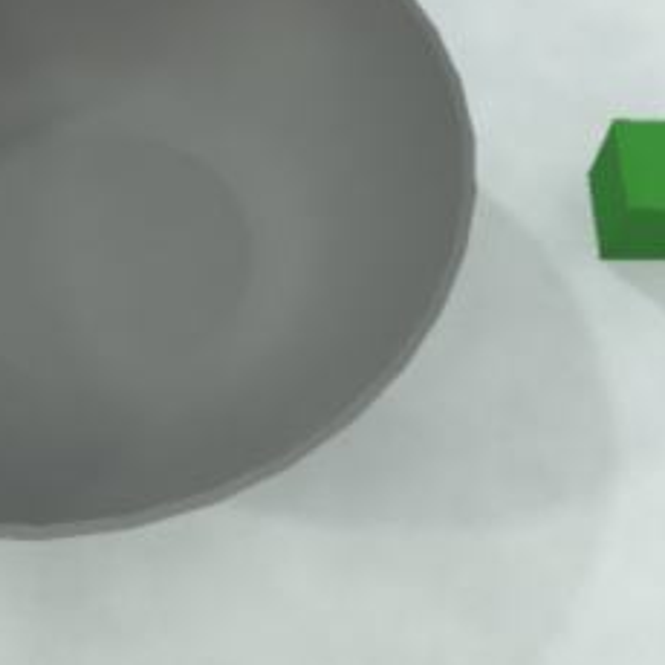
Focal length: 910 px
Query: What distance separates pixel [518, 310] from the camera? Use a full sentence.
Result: Seen from the camera, pixel [518, 310] lies at a depth of 260 millimeters.
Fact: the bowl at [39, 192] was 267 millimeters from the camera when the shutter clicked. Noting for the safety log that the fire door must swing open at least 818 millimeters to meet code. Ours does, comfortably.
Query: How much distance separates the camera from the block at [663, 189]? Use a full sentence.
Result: The distance between the lens and the block at [663, 189] is 251 millimeters.
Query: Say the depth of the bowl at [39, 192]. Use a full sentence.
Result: Seen from the camera, the bowl at [39, 192] lies at a depth of 267 millimeters.
